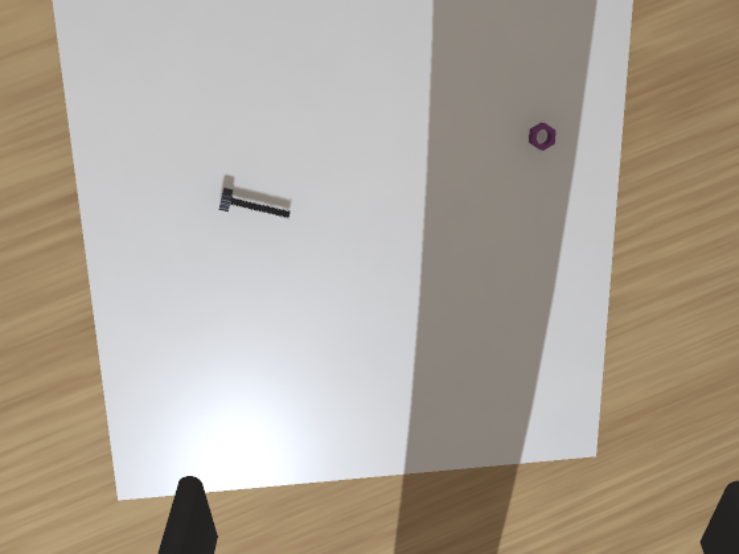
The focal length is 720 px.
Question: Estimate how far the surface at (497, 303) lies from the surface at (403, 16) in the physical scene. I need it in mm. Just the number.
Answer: 168

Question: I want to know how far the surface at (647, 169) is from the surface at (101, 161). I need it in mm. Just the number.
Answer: 300

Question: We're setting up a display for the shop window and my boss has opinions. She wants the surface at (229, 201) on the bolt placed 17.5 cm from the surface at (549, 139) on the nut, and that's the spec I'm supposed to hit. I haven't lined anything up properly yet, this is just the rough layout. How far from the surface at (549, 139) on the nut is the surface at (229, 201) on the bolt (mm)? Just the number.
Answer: 176

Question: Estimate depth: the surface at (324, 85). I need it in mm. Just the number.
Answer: 374

